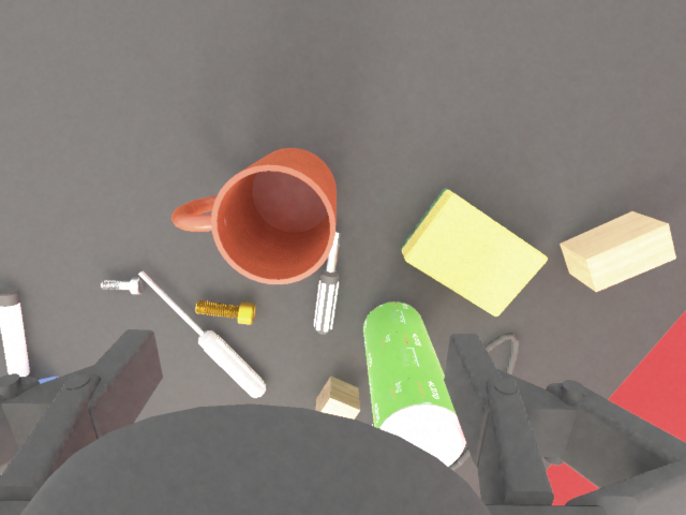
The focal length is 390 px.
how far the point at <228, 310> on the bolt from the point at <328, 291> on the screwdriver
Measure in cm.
I get 8.6cm.
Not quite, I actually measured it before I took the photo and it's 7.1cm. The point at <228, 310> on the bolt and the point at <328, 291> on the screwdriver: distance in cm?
It's 7.1cm, as stated.
